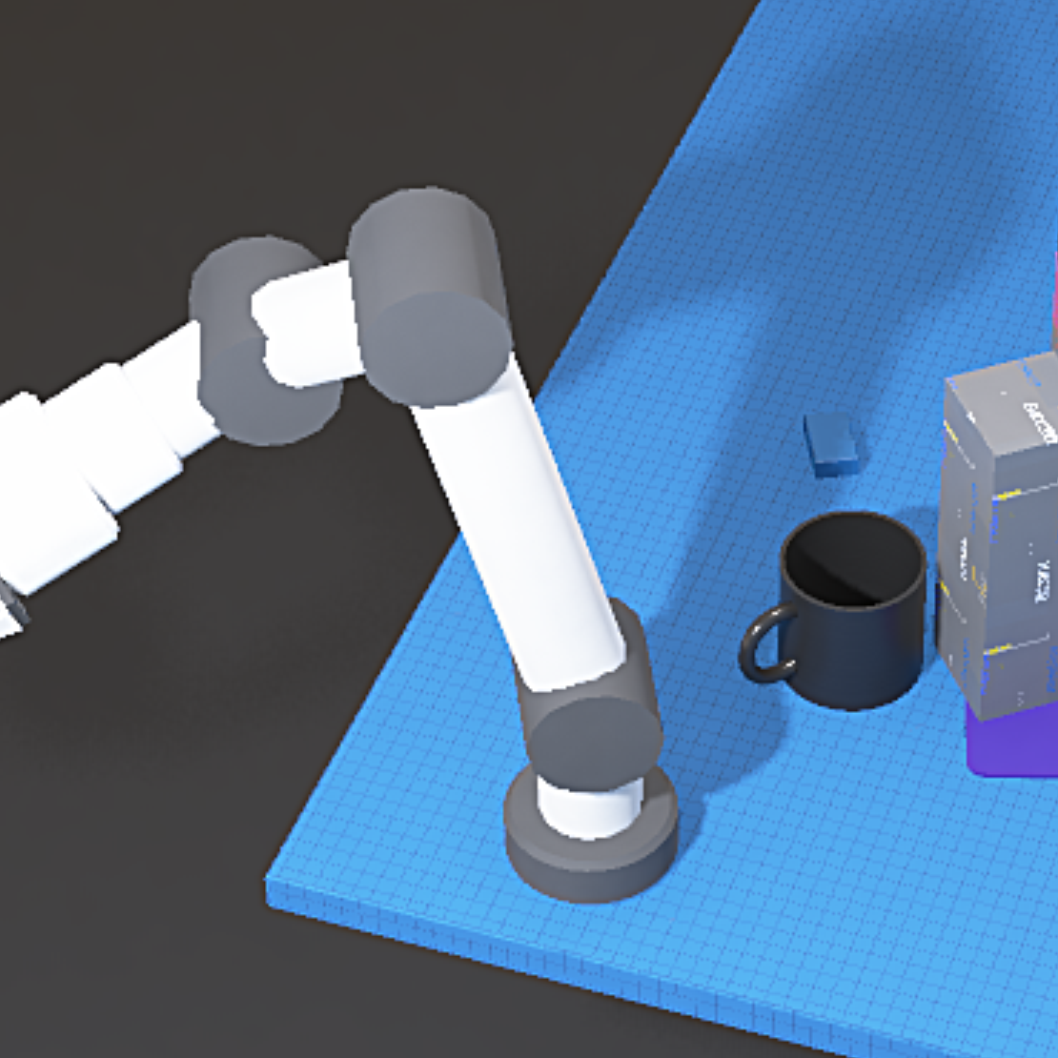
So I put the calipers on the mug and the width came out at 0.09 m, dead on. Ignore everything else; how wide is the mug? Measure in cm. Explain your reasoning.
Physical span = 9.0 cm (as stated)
Answer: 9.0 cm
